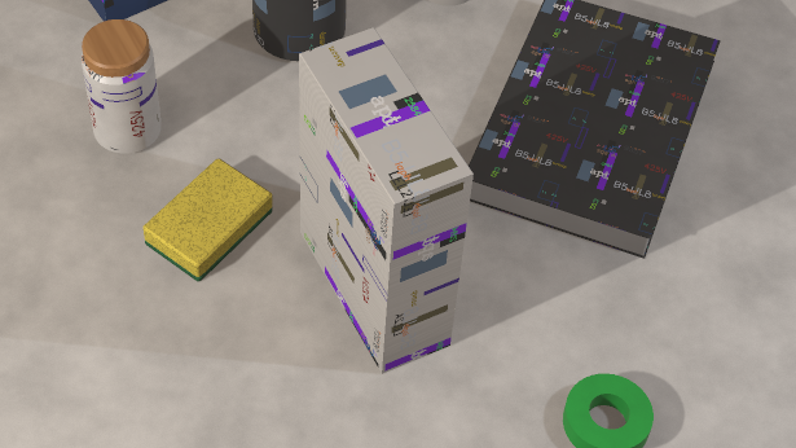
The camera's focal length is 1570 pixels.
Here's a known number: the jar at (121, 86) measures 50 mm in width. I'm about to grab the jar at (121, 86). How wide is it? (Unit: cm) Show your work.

Physical size = 5.0 cm, as given
So the width is 5.0 cm.
